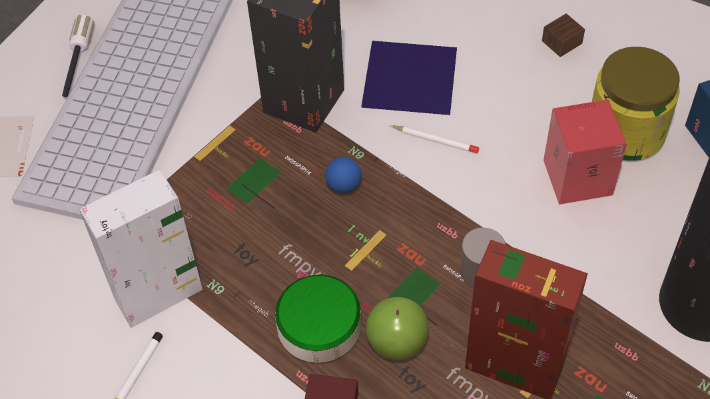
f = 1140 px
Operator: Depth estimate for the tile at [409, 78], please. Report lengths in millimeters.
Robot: 1345 millimetres
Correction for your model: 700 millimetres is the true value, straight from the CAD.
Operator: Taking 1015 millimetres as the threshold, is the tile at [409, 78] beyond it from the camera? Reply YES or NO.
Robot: NO
